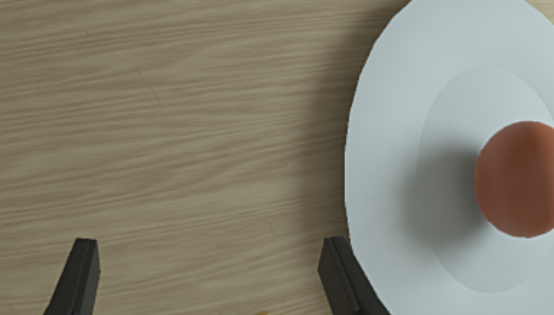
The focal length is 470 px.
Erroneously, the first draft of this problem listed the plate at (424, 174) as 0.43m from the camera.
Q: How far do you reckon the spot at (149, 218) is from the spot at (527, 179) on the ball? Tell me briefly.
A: Estimated: 0.204m.
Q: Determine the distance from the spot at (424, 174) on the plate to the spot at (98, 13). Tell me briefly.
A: About 0.212m.
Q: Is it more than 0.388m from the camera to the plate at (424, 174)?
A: No.
